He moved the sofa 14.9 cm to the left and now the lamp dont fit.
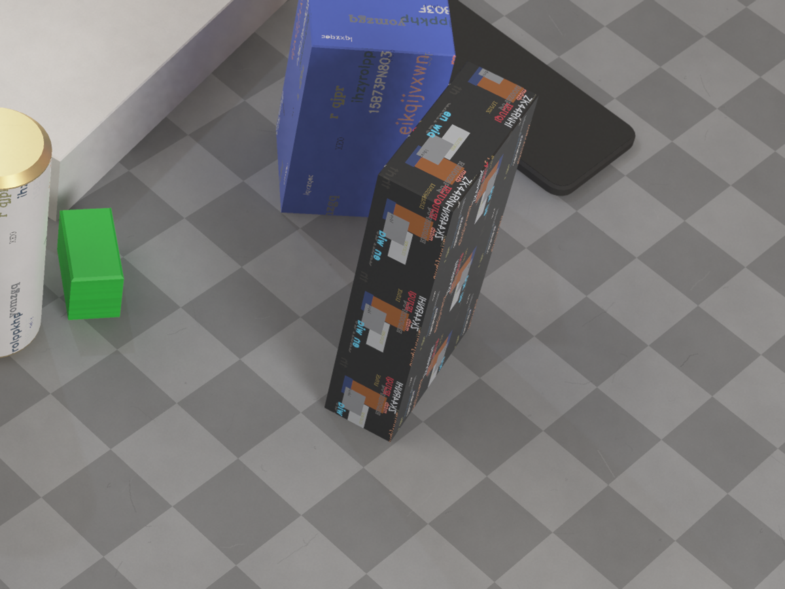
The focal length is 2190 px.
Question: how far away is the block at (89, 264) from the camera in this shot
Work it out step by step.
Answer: Real size: about 3.2 cm
Edges: (60, 268), (120, 258)
Apparent size = sqrt((120 - 60)^2 + (268 - 258)^2) = 61 px
Depth = focal length * real size / apparent size = 2190 * 3.2 / 61 = 114.9 cm
